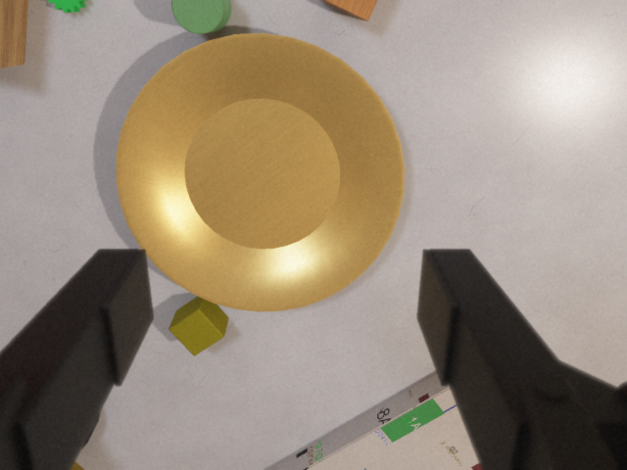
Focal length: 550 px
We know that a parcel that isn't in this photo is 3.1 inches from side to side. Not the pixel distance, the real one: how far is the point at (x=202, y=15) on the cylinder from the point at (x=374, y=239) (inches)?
7 inches

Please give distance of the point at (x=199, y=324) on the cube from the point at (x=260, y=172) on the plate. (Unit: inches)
4.6 inches

